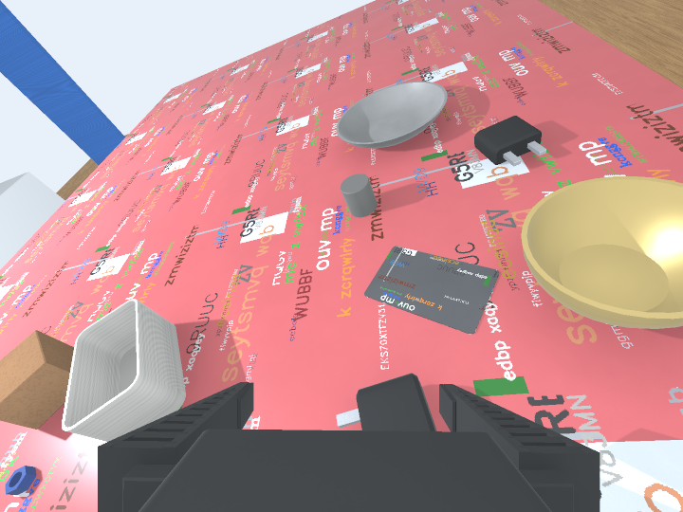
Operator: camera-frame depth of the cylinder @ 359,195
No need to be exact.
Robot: 30 cm
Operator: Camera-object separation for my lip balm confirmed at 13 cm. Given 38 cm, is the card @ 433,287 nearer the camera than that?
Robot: yes
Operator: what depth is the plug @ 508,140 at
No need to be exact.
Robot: 28 cm
